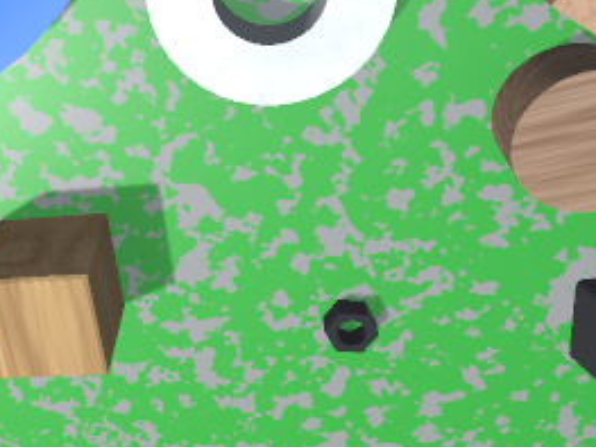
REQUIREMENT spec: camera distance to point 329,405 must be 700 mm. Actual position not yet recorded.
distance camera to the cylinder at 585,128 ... 243 mm
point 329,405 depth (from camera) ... 322 mm
